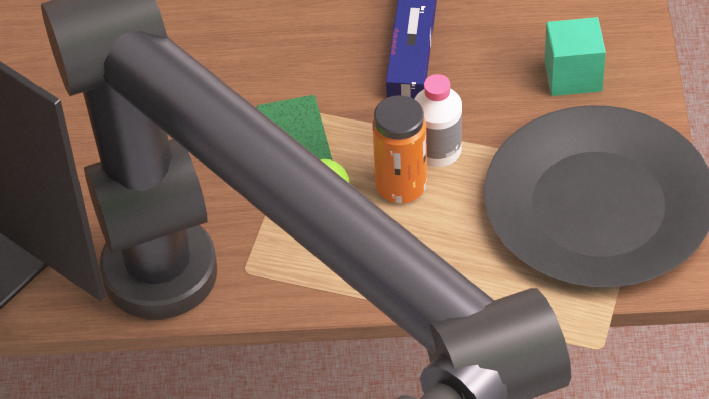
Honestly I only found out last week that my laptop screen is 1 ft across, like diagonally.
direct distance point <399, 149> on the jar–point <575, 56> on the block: 0.9 ft
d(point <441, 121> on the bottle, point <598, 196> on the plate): 0.7 ft
